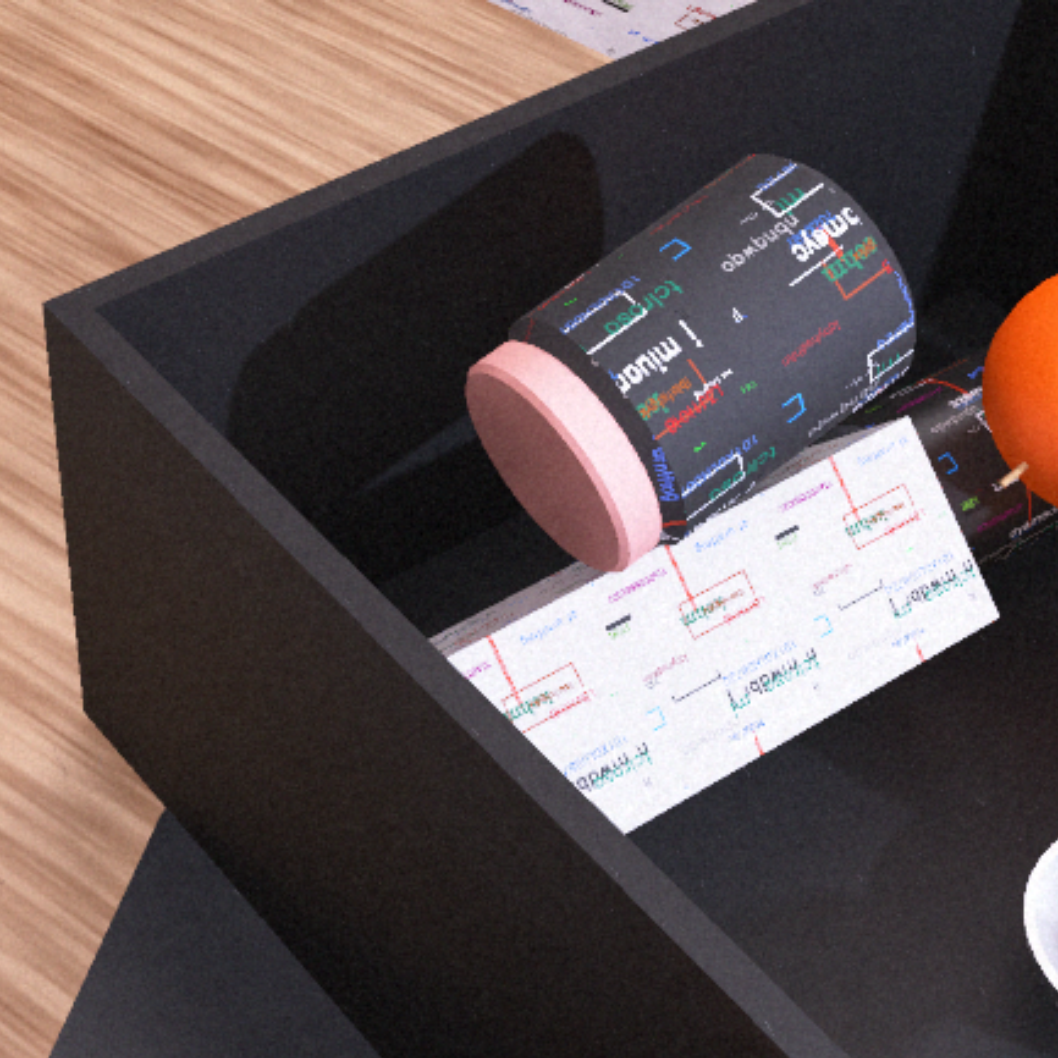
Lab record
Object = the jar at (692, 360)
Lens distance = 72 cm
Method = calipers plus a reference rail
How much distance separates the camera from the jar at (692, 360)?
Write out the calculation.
Depth ~ 72.0 cm (given)
There's nothing to calculate: the depth is 72.0 cm.
